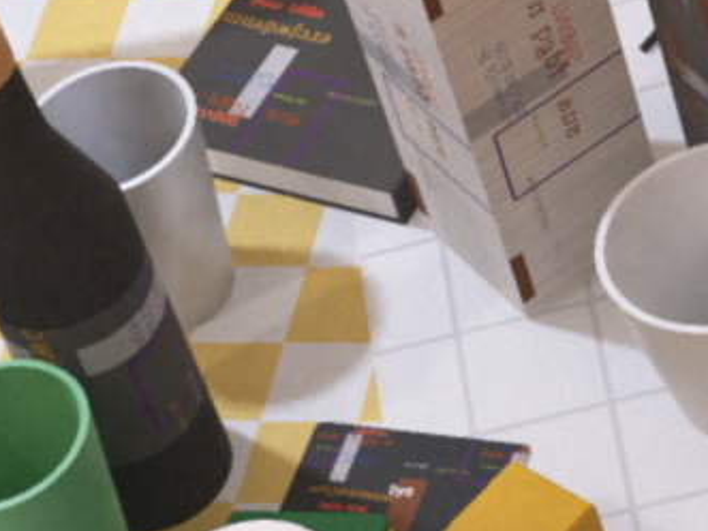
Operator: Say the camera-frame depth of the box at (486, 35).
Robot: It's 4.3ft away.
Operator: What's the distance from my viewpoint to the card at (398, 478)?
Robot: 4.5ft from the camera.
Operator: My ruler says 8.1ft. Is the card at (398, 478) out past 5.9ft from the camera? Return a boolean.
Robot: True
